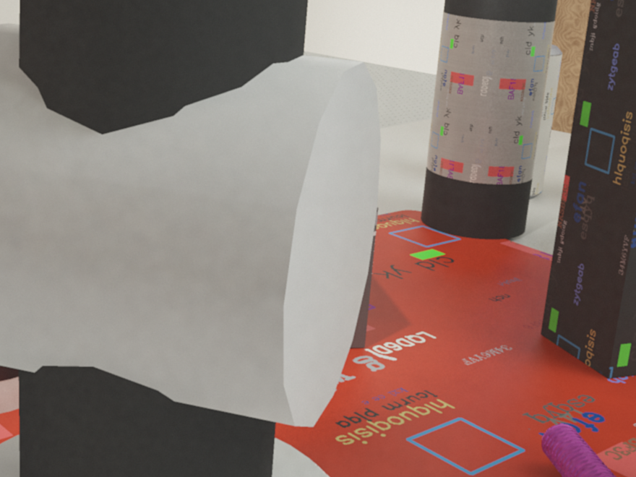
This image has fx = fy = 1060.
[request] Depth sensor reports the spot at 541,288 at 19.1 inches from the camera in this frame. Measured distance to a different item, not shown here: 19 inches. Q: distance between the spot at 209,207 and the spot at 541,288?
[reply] 12.9 inches
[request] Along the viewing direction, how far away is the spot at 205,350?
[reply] 7.4 inches
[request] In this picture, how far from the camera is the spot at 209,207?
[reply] 7.1 inches
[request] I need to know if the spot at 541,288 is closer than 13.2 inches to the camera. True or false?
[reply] false
